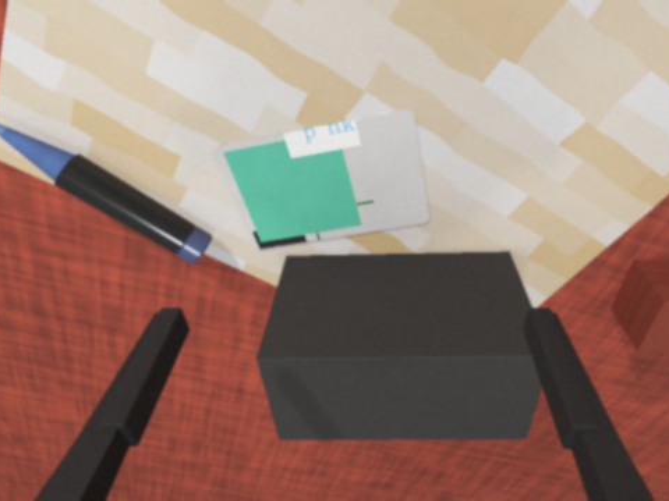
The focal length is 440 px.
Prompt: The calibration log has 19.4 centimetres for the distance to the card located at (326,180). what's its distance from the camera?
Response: 19.4 centimetres.

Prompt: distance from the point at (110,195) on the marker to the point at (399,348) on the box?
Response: 13.4 centimetres.

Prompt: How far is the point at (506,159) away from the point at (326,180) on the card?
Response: 7.7 centimetres.

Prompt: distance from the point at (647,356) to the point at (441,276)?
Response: 15 centimetres.

